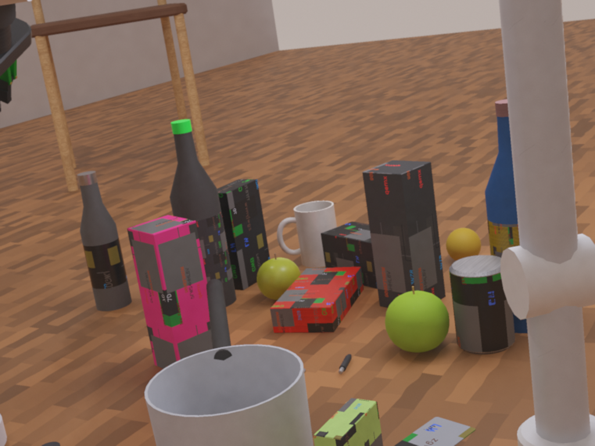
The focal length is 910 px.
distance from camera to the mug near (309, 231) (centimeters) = 157
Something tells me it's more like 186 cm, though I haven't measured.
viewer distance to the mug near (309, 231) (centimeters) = 157
